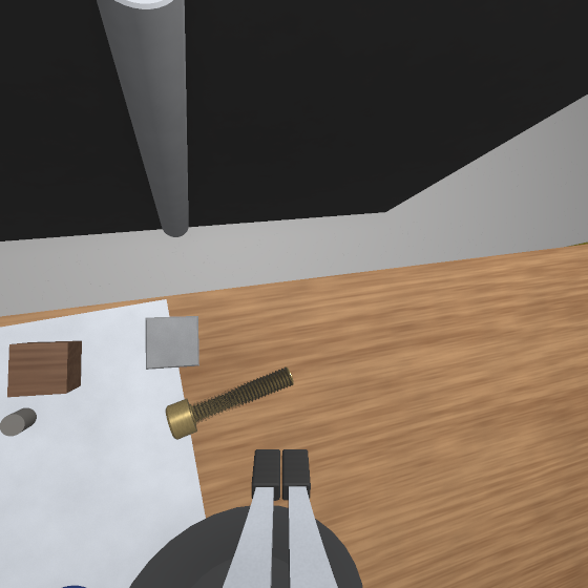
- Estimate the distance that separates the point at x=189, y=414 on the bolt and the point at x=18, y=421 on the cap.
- 131 millimetres
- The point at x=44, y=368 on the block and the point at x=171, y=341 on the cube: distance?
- 96 millimetres
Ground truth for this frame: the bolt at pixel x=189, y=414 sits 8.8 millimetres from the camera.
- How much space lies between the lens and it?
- 8.8 millimetres can't be right. It looks like about 324 millimetres.
